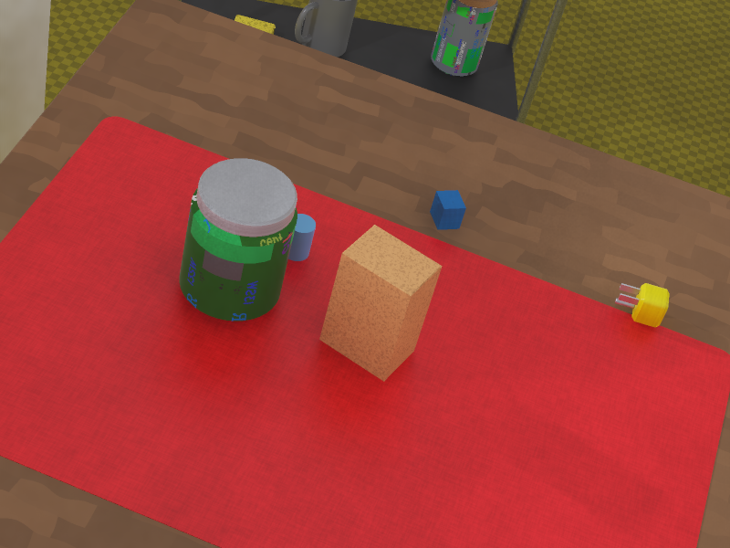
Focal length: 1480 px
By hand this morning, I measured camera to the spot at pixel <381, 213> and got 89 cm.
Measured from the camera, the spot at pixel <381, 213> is 89 cm away.
